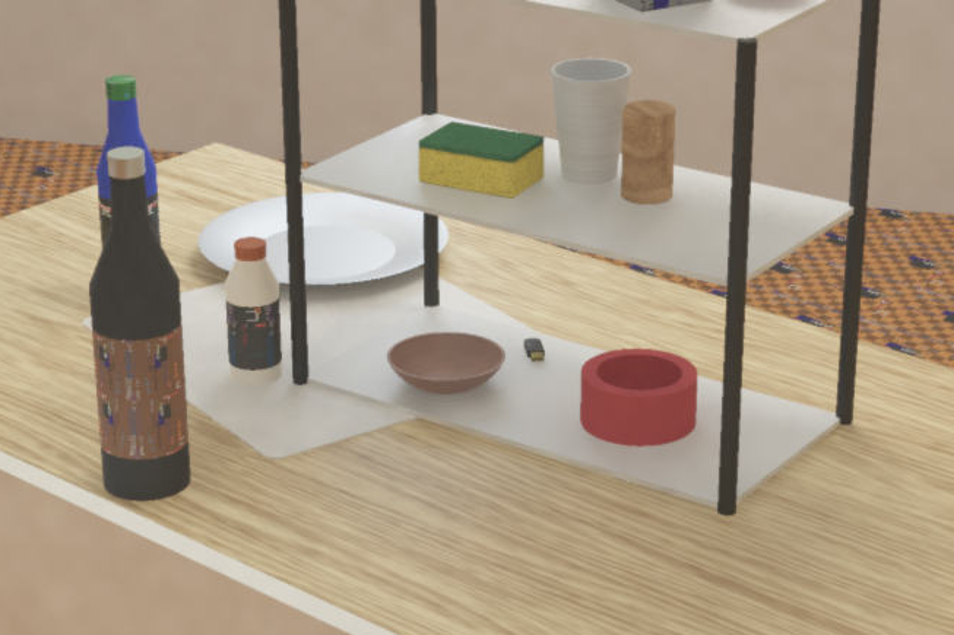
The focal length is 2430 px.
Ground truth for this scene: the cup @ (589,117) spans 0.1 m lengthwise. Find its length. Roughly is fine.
0.1 m
